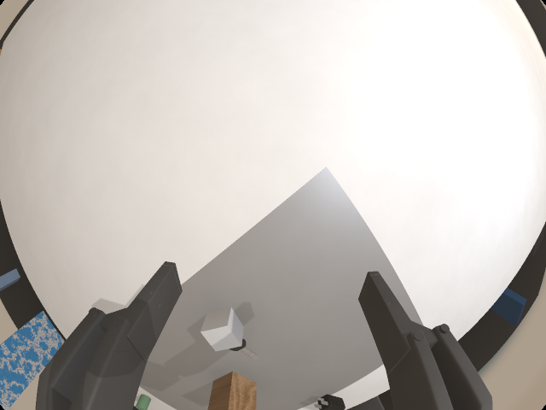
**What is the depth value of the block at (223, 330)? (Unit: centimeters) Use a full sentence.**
The z-distance from the camera to the block at (223, 330) is 16 cm.

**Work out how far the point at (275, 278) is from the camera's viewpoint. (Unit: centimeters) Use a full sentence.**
The scene depth at the point at (275, 278) is 18.4 cm.

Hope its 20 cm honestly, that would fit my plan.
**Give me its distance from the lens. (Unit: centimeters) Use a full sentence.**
The distance from the camera to the point at (275, 278) is 18.4 cm.

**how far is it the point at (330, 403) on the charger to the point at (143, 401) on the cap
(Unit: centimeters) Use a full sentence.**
The point at (330, 403) on the charger and the point at (143, 401) on the cap are 31.6 cm apart.

